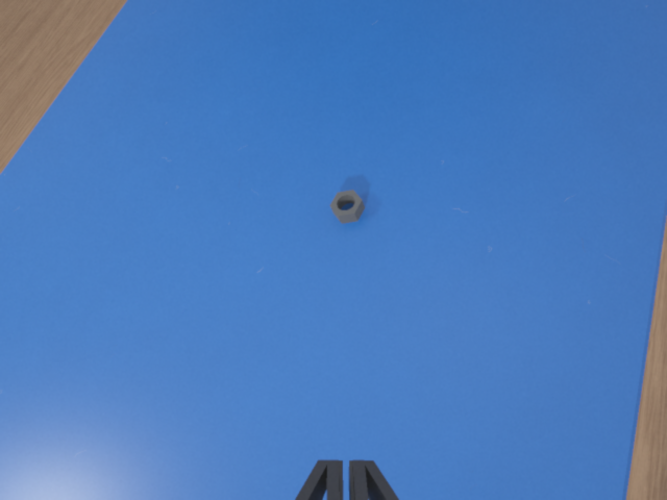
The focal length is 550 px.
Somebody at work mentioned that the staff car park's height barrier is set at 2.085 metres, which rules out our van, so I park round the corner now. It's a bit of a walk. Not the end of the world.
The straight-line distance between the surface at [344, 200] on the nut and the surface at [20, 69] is 2.21 metres.
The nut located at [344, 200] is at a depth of 0.374 metres.
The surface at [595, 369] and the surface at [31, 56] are 2.397 metres apart.
